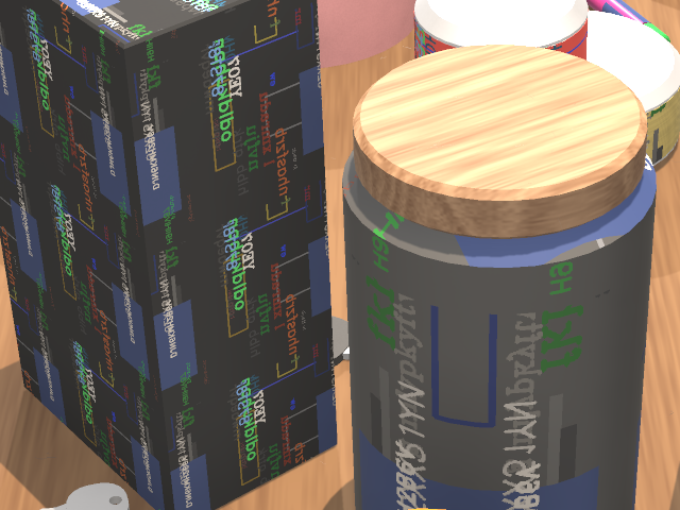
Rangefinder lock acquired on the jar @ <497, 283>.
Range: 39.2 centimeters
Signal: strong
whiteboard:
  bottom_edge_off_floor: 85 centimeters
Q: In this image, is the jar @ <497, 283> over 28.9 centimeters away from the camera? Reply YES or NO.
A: YES
